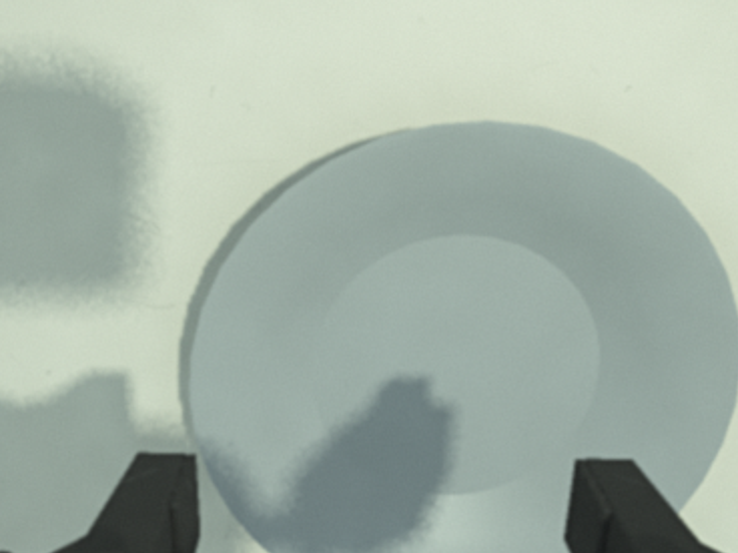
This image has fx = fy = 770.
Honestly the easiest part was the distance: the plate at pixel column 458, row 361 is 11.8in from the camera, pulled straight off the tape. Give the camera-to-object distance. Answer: 11.8in
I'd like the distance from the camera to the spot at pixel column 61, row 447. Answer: 12.2in
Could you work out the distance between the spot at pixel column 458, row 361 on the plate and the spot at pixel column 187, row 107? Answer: 5.4in
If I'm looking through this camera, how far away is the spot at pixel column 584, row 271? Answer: 11.3in
